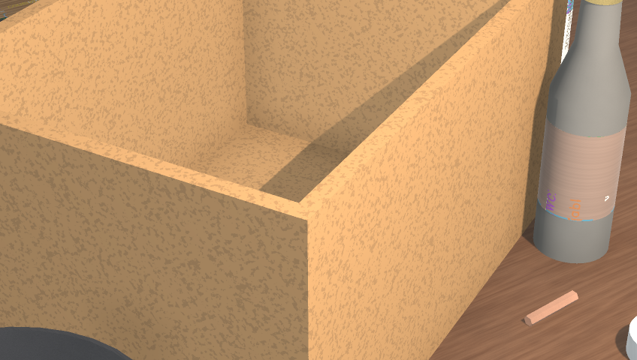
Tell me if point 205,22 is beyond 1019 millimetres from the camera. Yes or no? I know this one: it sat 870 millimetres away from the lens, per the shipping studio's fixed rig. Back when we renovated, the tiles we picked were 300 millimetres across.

no

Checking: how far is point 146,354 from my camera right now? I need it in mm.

633

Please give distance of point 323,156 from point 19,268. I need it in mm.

318

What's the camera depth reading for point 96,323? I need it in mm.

641

